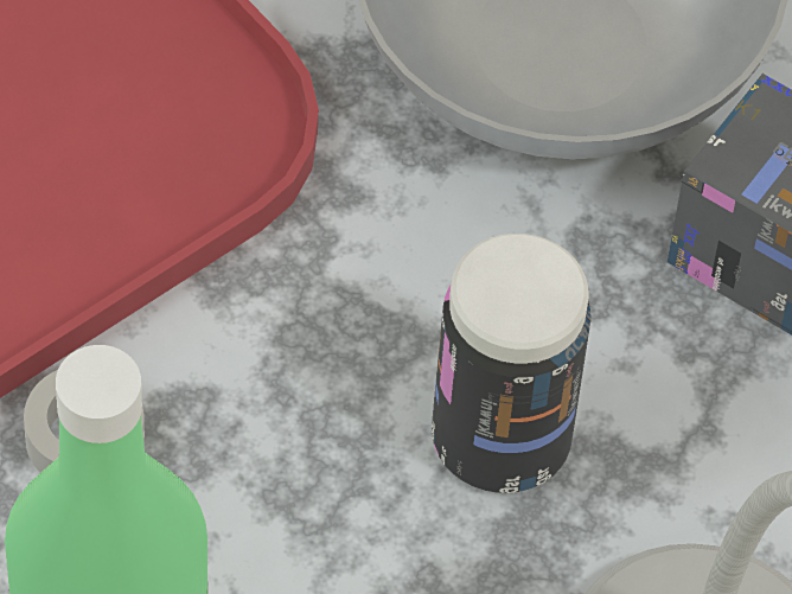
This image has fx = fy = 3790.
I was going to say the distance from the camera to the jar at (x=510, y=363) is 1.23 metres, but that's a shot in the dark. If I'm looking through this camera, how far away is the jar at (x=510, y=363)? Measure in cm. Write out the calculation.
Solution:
True size ~ 5.9 cm
Endpoints: (439, 356), (582, 370)
Size in the image = sqrt((582 - 439)**2 + (370 - 356)**2) = 144 px
Depth = focal length * true size / size in the image = 3790 * 5.9 / 144 = 155.3 cm
